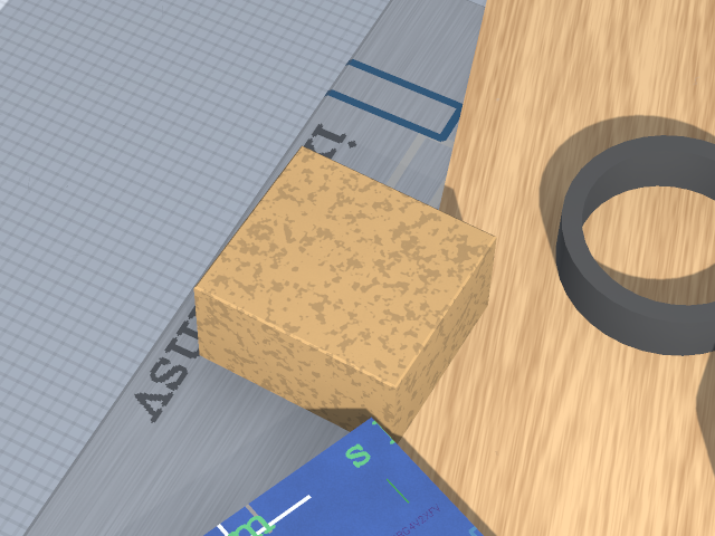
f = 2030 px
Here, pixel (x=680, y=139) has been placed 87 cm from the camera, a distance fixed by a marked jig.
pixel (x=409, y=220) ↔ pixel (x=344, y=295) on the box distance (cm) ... 4.4
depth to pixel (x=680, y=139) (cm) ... 87
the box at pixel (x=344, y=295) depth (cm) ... 79
